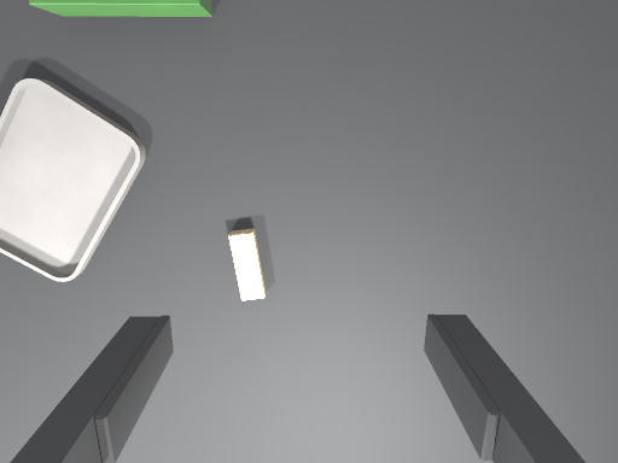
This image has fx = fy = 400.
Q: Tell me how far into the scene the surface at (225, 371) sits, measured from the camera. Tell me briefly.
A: Approximately 43cm.
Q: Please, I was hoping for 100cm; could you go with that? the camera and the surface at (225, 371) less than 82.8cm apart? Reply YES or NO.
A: YES.
